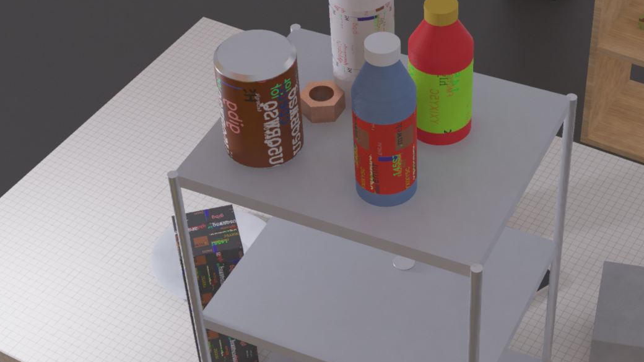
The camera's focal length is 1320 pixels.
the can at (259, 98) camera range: 1155 mm
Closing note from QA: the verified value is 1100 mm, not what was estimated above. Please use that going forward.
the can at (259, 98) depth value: 1100 mm
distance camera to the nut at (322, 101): 1192 mm
